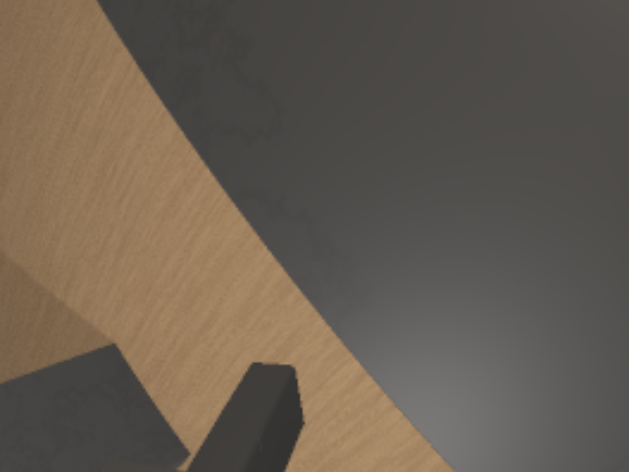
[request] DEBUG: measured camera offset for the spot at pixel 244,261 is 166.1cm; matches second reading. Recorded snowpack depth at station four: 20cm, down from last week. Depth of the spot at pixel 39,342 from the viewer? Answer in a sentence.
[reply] The depth is 257.9cm.
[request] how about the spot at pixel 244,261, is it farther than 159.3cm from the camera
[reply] Yep
